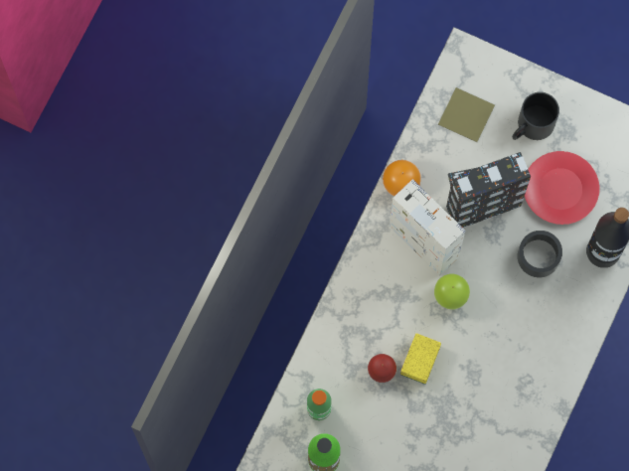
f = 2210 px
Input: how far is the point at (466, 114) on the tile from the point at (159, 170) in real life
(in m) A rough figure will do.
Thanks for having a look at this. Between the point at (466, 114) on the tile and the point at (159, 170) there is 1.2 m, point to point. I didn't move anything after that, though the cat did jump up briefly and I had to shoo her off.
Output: 1.2
